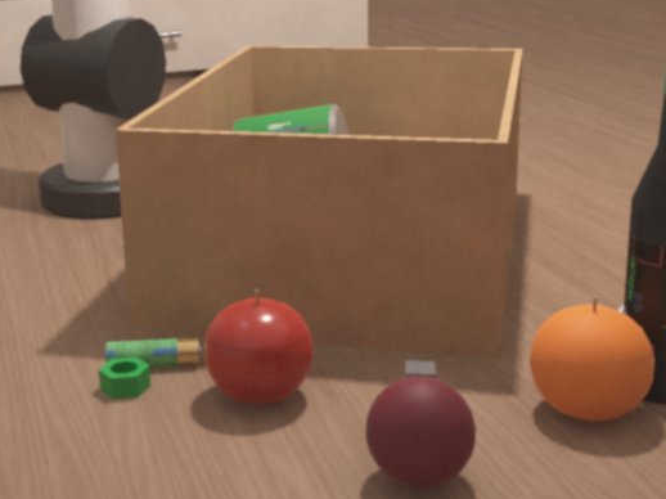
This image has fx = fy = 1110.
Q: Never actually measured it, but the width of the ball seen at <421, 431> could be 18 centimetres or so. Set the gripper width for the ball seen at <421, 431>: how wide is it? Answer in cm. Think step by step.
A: Distance from the camera ≈ 65.8 cm
Edges: (381, 392), (460, 471)
Apparent size = √((460 − 381)² + (471 − 392)²) = 112 px
Actual size = distance from the camera × apparent size / focal length = 65.8 × 112 / 1110 = 6.6 cm
